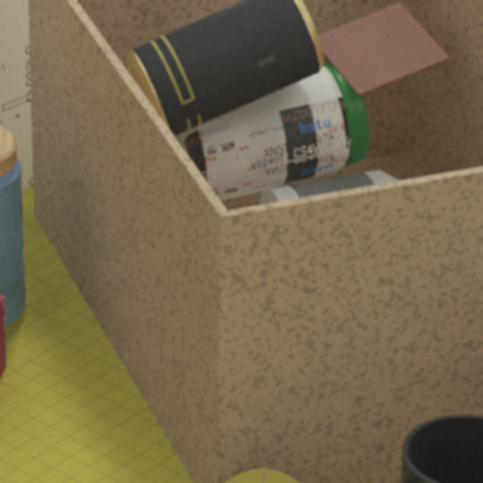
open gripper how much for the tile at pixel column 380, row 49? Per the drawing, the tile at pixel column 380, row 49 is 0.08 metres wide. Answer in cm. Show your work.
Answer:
Actual size = 8.0 cm, as given
Answer: 8.0 cm
